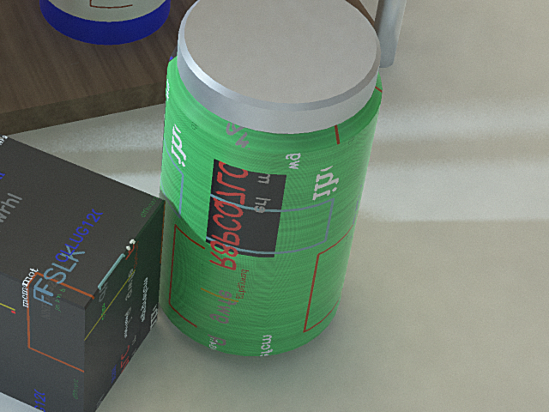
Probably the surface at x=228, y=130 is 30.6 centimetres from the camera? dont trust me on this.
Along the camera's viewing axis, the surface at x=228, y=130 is 54.1 centimetres out.
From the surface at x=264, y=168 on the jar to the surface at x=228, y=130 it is 2 centimetres.
